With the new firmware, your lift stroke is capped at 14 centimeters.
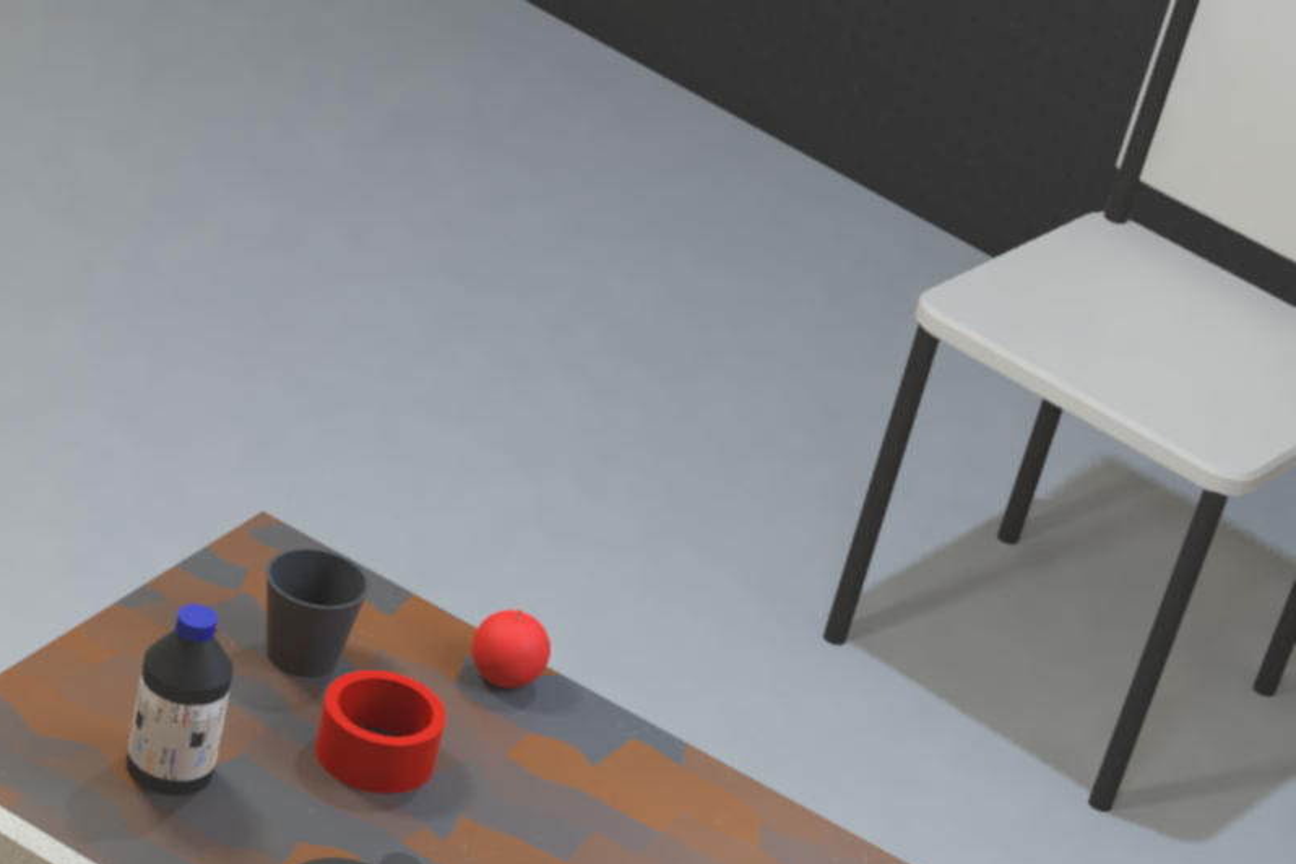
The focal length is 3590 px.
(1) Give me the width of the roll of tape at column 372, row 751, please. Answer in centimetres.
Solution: 9 centimeters
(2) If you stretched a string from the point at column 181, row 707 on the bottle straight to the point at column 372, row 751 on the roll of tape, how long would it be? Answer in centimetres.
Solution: 17 centimeters
